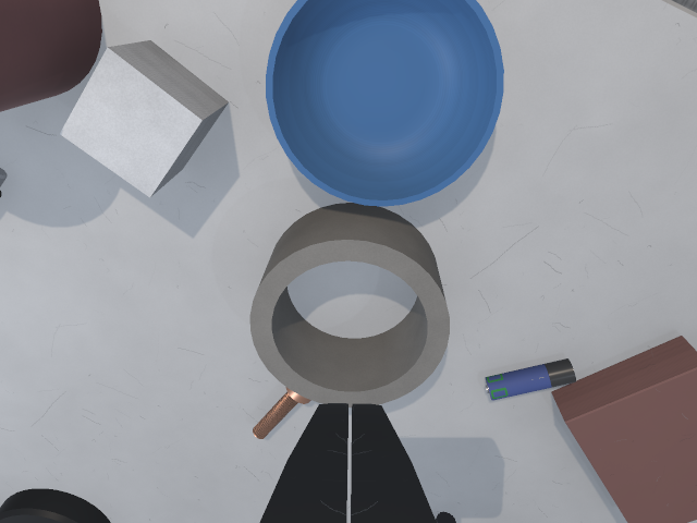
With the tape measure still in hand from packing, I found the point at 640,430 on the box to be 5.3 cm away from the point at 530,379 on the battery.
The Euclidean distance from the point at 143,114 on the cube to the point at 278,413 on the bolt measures 15.1 cm.
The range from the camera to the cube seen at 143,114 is 16.6 cm.
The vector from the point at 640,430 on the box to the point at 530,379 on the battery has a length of 5.3 cm.
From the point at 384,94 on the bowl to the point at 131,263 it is 13.3 cm.
